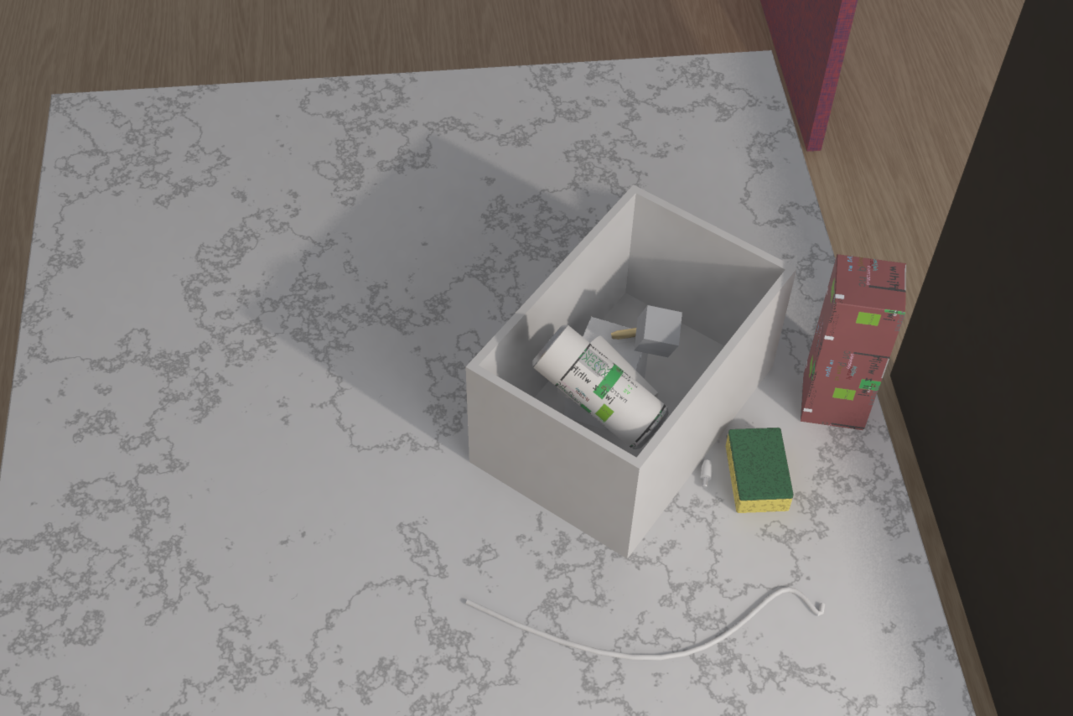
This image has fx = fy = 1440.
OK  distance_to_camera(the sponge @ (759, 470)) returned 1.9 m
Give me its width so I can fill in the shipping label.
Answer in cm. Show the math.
Distance from the camera: about 190.0 cm, as given
Endpoints: (730, 475), (787, 465)
Size in pixels = sqrt((787 - 730)^2 + (475 - 465)^2) = 58 px
Real size = distance from the camera * size in pixels / focal length = 190.0 * 58 / 1440 = 7.7 cm
